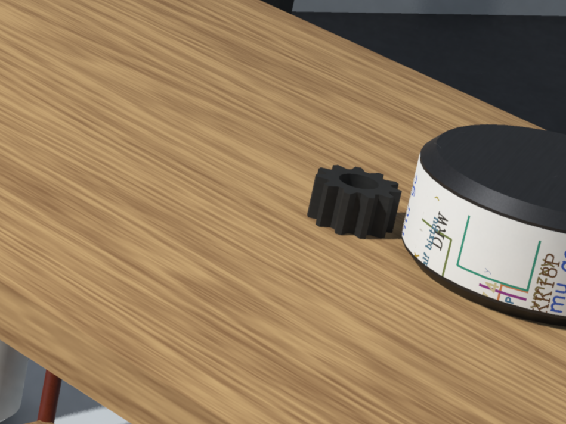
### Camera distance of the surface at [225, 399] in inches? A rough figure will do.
23 inches from the camera.

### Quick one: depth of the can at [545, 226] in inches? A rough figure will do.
Roughly 26 inches from the viewpoint.

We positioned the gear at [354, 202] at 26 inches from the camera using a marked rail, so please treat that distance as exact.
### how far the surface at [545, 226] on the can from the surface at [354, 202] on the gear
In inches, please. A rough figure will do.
3 inches

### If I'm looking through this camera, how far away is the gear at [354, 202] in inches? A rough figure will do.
It's 26 inches, as stated.

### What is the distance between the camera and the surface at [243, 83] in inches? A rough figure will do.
The camera is 31 inches from the surface at [243, 83].

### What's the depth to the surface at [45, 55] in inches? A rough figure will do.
30 inches from the camera.

